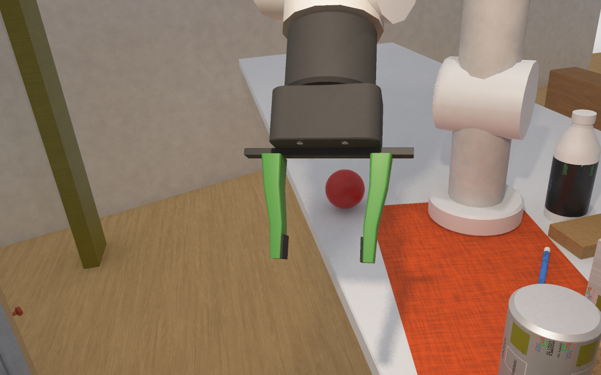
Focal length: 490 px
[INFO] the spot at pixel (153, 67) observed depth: 106 in.
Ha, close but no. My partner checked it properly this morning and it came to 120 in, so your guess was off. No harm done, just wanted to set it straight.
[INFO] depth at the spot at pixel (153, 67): 120 in.
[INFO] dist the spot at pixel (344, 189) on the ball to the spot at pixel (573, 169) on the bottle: 15 in.
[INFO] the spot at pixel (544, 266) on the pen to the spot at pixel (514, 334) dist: 11 in.
